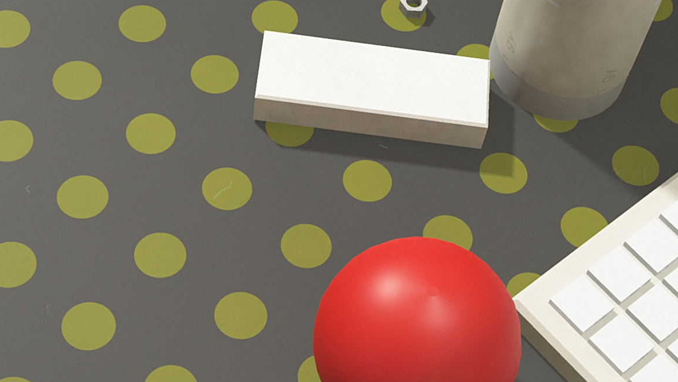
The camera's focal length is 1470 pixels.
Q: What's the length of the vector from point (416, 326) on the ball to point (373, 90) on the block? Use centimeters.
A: 13.2cm
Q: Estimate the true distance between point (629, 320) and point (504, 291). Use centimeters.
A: 6.7cm
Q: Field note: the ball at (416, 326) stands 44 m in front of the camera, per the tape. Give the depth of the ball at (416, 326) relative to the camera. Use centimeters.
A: 44 m can't be right. It looks like about 43.7cm.
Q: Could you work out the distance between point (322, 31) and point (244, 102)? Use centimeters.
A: 4.7cm
